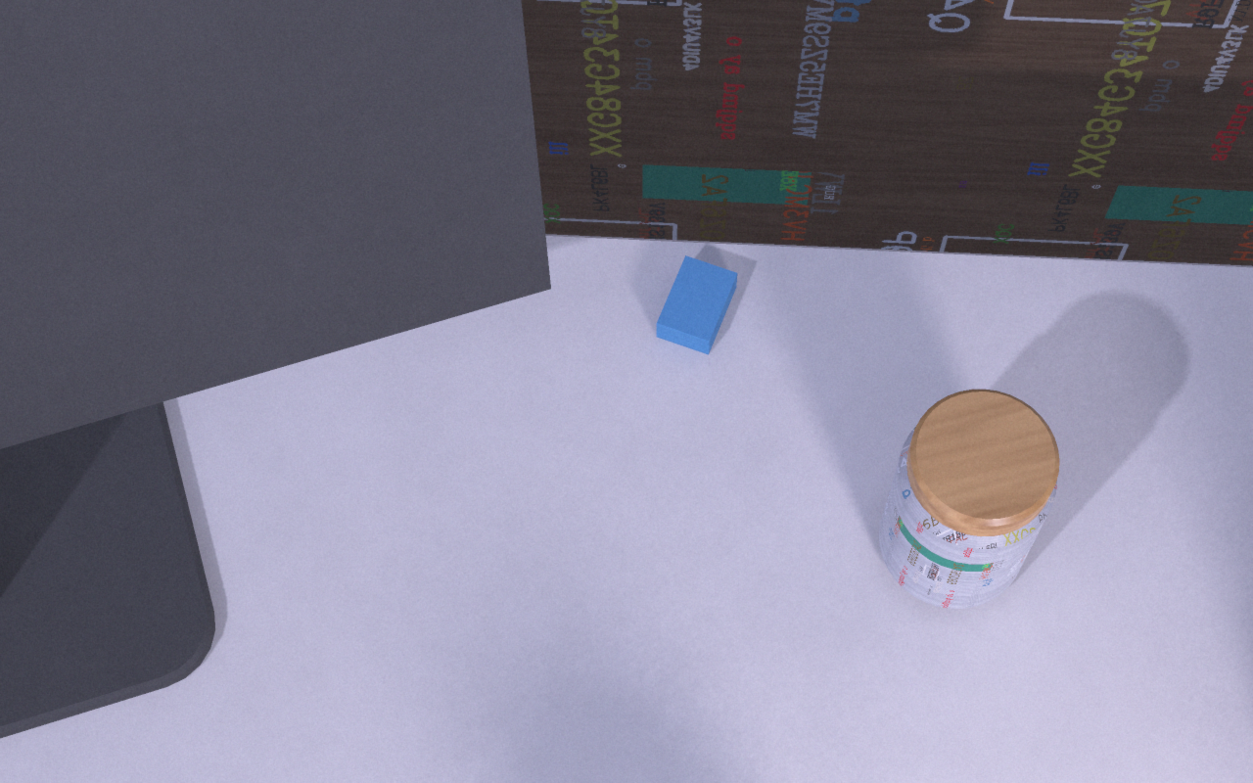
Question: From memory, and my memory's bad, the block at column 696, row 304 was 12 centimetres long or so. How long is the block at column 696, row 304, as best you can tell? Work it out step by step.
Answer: Depth ≈ 84.9 cm
Edges: (679, 345), (712, 265)
Apparent span = √((712 - 679)² + (345 - 265)²) = 87 px
Focal length ≈ 1940 px
True span = depth · apparent span / focal length = 84.9 · 87 / 1940 = 3.8 cm
